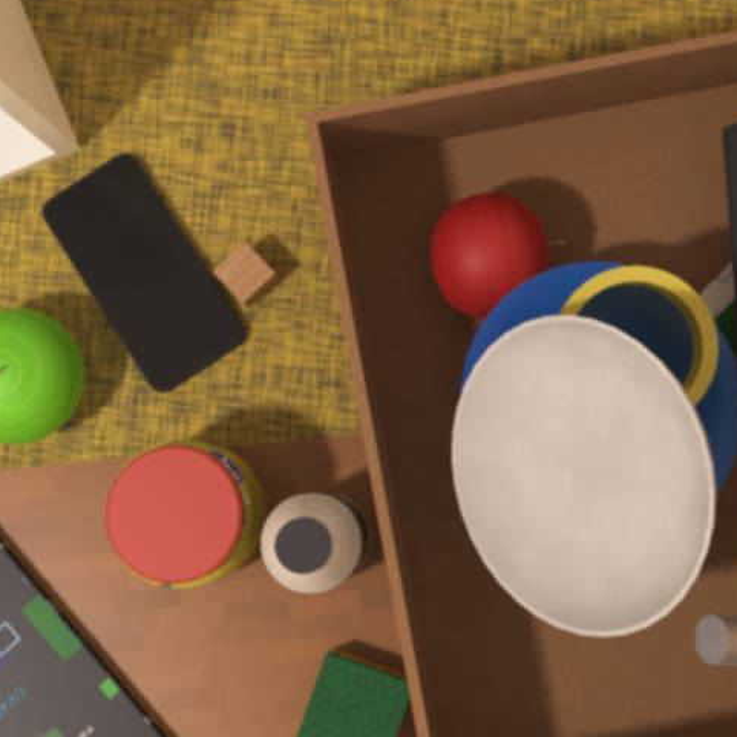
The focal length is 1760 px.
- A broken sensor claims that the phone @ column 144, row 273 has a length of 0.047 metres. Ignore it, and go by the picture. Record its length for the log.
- approx. 0.144 metres
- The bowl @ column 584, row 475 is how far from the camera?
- approx. 0.985 metres
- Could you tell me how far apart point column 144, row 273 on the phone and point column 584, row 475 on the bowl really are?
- approx. 0.314 metres
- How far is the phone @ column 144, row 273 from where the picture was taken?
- approx. 1.11 metres
